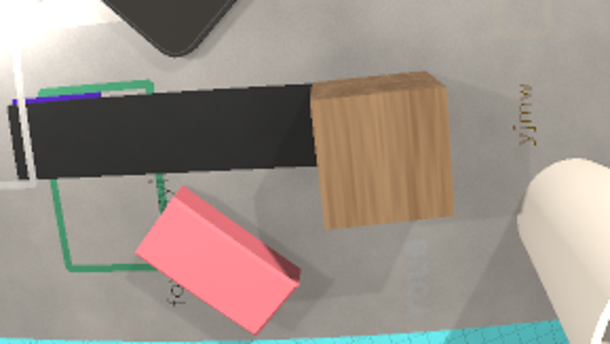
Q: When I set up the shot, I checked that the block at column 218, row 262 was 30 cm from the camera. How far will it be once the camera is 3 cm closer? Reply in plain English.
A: That comes to 27 cm.
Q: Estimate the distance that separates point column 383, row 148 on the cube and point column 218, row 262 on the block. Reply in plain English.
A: Straight line: 10.1 cm.
